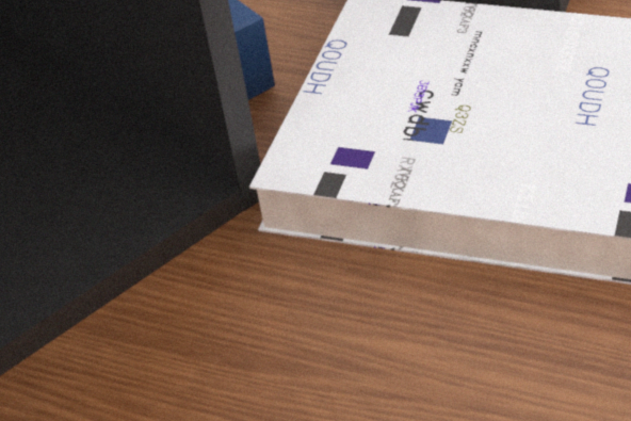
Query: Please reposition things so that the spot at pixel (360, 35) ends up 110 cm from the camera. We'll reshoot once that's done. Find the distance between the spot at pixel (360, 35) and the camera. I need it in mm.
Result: 552 millimeters
